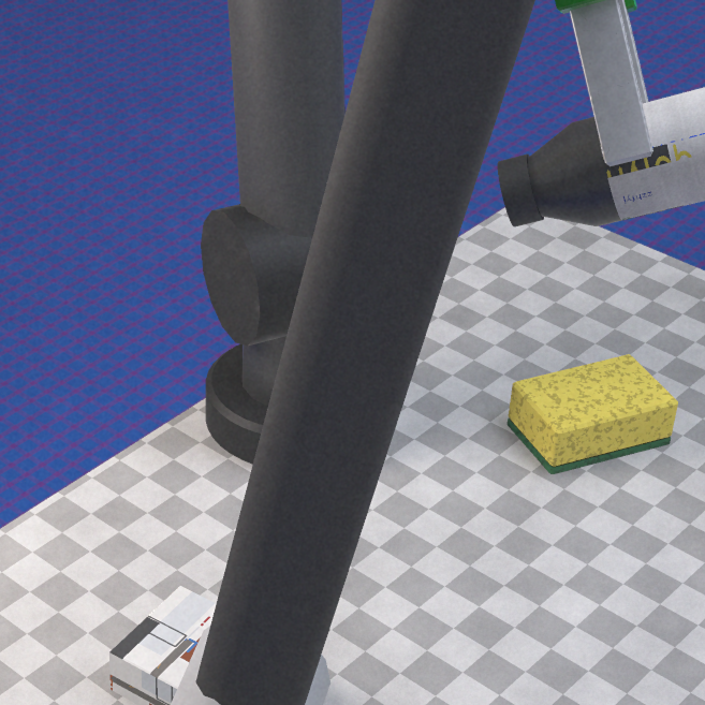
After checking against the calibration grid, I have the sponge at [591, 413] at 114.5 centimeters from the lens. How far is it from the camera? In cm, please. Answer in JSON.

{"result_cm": 114.5}

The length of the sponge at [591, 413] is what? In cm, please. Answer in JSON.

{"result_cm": 10.3}

